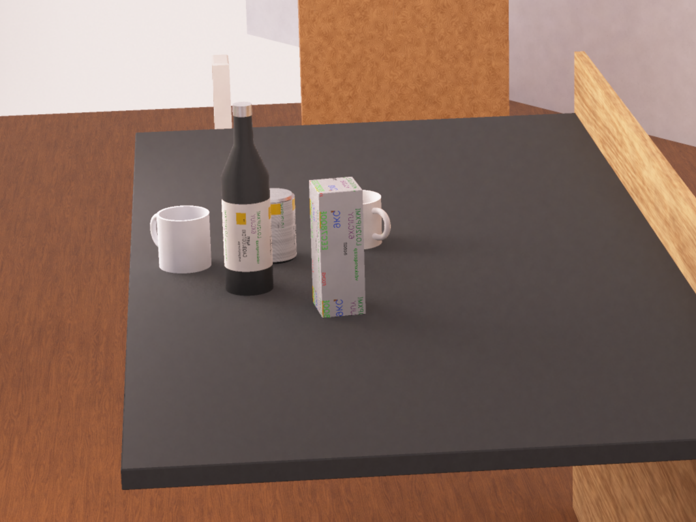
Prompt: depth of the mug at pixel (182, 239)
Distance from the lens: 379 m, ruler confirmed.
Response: 379 m can't be right. It looks like about 379 centimetres.

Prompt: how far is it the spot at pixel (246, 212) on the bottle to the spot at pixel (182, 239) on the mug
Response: 18 centimetres

